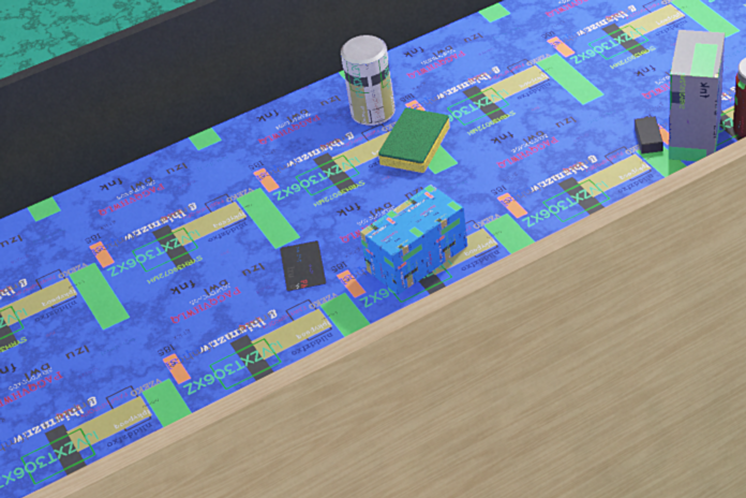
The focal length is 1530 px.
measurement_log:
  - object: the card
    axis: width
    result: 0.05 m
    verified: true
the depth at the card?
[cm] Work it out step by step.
Actual size = 5.0 cm (your figure)
Edge pixels: (283, 269), (321, 262)
Apparent size = sqrt((321 - 283)**2 + (269 - 262)**2) = 39 px
Depth = focal length * actual size / apparent size = 1530 * 5.0 / 39 = 196.2 cm
